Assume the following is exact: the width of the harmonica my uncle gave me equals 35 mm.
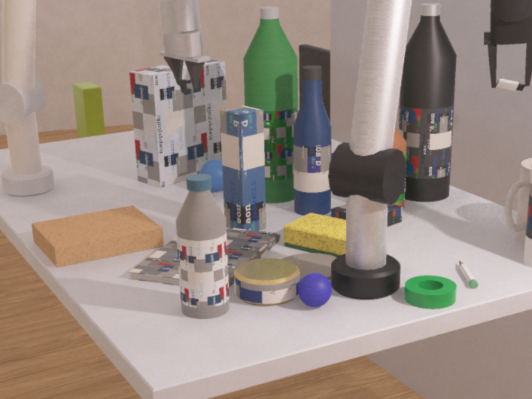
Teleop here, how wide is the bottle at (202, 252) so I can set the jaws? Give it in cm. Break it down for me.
Depth ≈ 114.4 cm
Edge pixels: (177, 247), (226, 245)
Span in the image = sqrt((226 - 177)^2 + (247 - 245)^2) = 49 px
Focal length ≈ 950 px
Physical span = depth * span in the image / focal length = 114.4 * 49 / 950 = 5.9 cm
